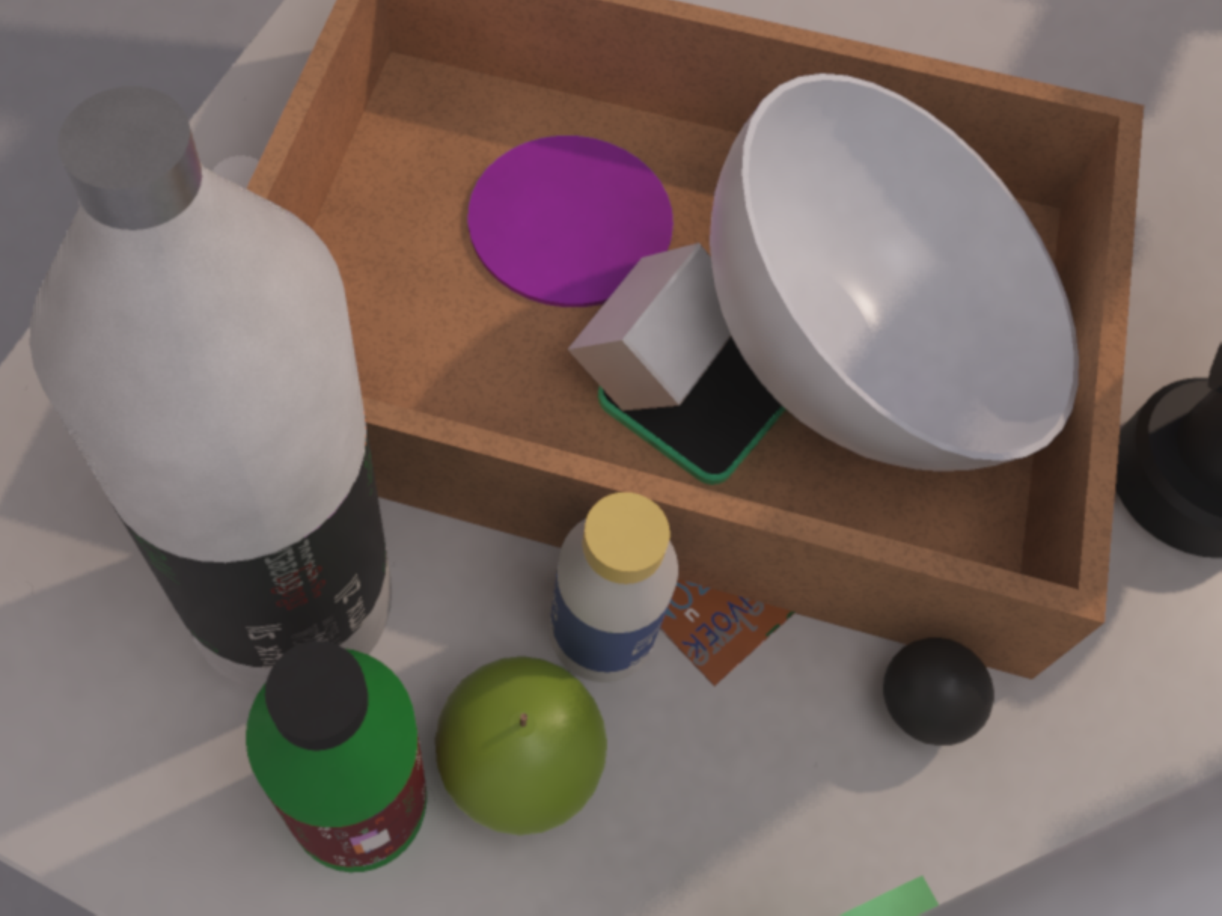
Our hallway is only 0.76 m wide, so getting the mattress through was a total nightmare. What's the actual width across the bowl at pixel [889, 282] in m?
0.177 m
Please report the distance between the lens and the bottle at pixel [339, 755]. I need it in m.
0.412 m
